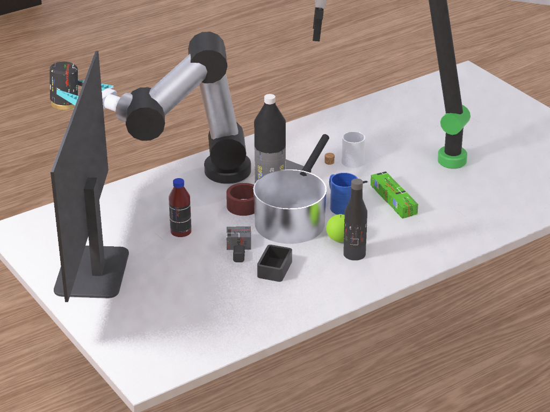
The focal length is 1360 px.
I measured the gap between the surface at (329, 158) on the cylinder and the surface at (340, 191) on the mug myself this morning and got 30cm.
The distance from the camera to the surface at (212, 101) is 416cm.
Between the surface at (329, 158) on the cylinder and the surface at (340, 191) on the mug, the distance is 30cm.
